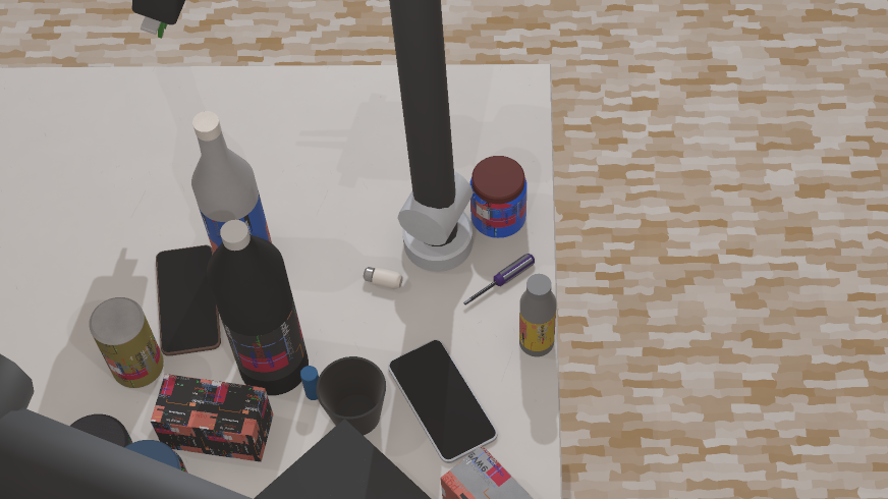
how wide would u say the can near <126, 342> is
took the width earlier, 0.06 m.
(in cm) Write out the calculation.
Physical size = 6.0 cm (as stated)
So the width is 6.0 cm.
